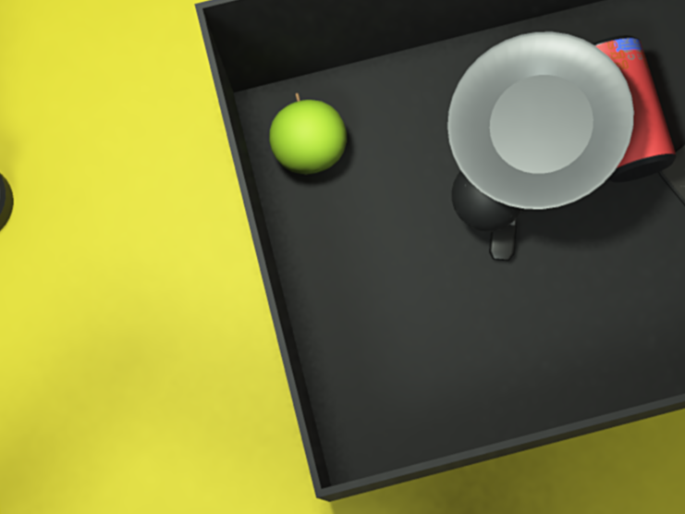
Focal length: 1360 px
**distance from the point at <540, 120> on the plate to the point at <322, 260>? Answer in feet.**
The segment joining the point at <540, 120> on the plate and the point at <322, 260> has a length of 0.8 feet.

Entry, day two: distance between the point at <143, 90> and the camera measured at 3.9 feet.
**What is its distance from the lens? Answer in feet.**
The point at <143, 90> sits 3.9 feet from the camera.

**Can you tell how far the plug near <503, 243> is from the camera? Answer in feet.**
Seen from the camera, the plug near <503, 243> lies at a depth of 3.7 feet.

